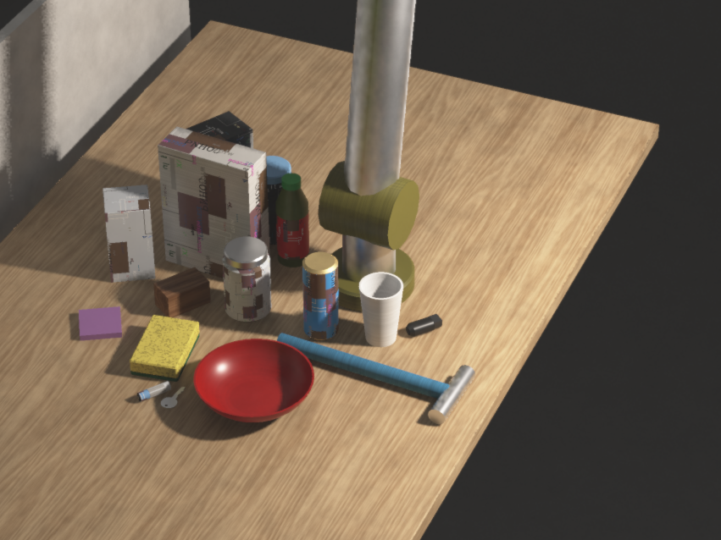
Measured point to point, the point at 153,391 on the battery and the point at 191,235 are 1 foot apart.
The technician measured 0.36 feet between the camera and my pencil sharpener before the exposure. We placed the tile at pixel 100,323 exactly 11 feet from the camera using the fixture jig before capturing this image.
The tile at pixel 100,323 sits 11 feet from the camera.
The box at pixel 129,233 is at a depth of 11 feet.
